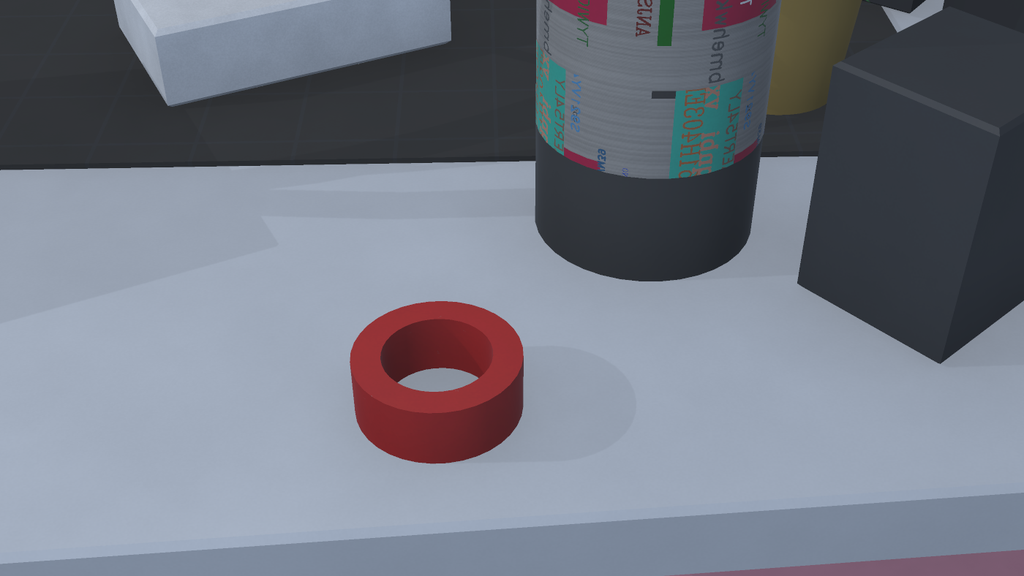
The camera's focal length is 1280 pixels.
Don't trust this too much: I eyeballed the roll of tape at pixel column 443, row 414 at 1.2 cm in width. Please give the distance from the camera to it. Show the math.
Actual size: about 4.7 cm
Edges: (352, 382), (523, 382)
Size in pixels = 523 - 352 = 171 px
Depth = focal length * actual size / size in pixels = 1280 * 4.7 / 171 = 35.2 cm
